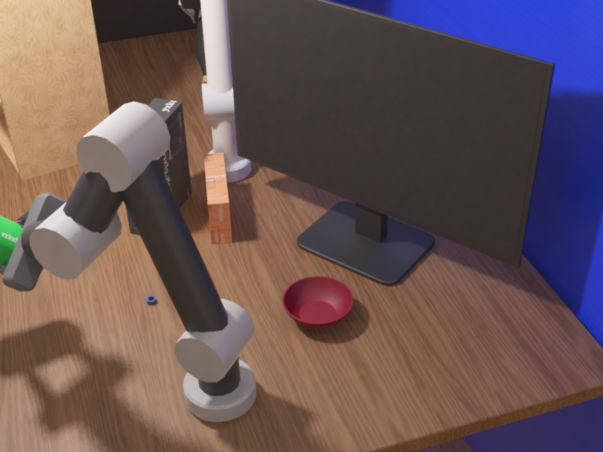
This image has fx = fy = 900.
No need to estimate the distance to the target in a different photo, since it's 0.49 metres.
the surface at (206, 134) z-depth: 2 metres
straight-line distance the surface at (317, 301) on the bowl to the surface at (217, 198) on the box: 0.27 metres
